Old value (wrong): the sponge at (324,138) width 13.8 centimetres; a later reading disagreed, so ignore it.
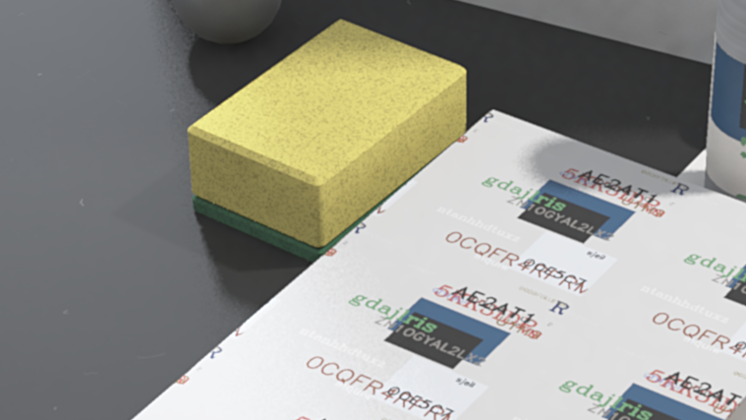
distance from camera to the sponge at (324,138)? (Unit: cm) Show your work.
Physical size ≈ 6.2 cm
Edges: (269, 70), (384, 202)
Size in the image = √((384 − 269)² + (202 − 70)²) = 175 px
Focal length ≈ 2730 px
Distance = focal length × physical size / size in the image = 2730 × 6.2 / 175 = 96.7 cm
